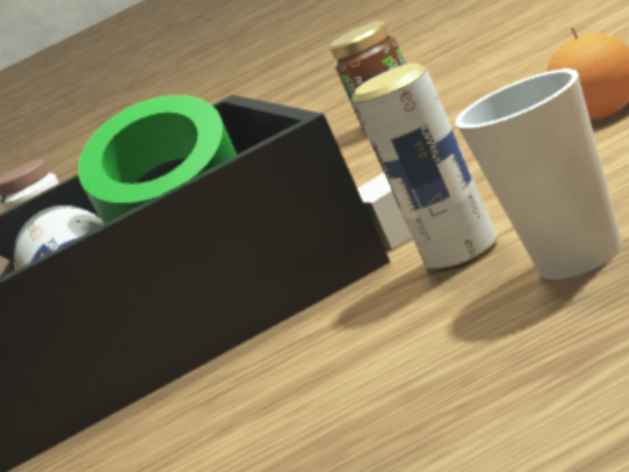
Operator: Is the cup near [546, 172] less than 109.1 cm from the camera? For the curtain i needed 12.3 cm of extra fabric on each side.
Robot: yes
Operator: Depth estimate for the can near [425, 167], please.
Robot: ~93.5 cm
